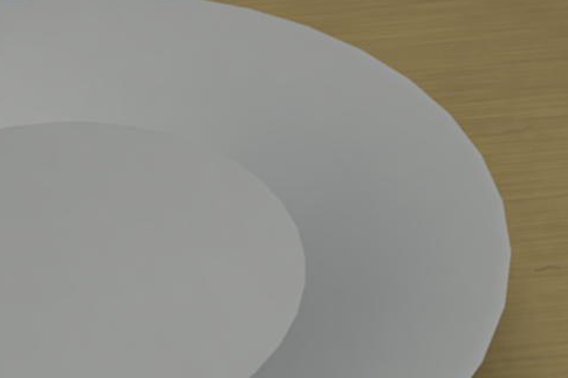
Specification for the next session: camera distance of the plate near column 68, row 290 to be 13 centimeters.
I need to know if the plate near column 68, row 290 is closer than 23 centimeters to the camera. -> Nope.
